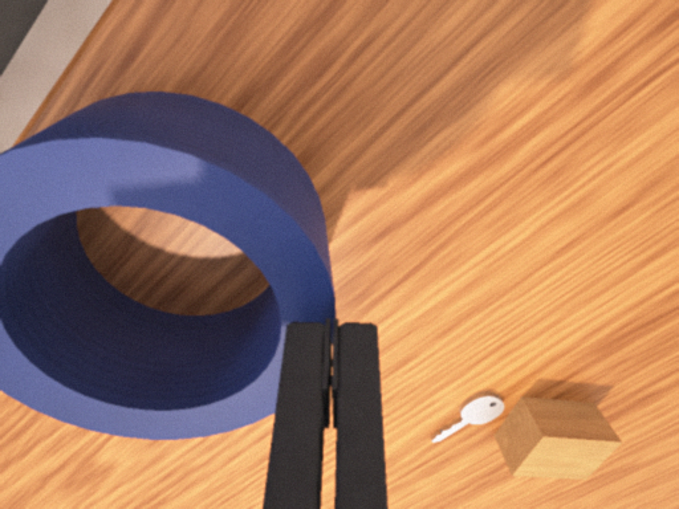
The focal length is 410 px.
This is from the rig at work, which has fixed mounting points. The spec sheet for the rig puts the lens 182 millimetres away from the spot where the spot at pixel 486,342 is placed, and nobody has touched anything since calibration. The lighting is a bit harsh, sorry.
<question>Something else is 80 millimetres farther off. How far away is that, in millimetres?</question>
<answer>262 millimetres</answer>
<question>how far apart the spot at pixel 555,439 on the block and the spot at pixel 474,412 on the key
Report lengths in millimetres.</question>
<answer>Approximately 36 millimetres</answer>
